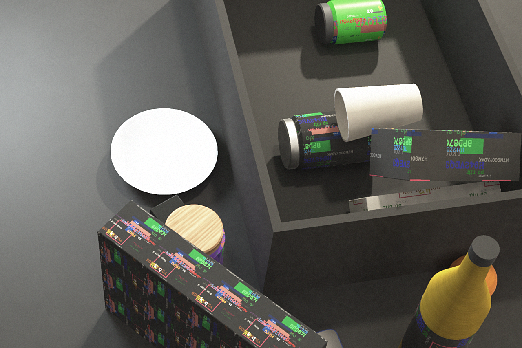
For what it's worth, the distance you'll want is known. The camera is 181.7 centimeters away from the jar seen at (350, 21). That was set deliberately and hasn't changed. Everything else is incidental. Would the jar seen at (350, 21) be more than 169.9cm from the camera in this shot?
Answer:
yes
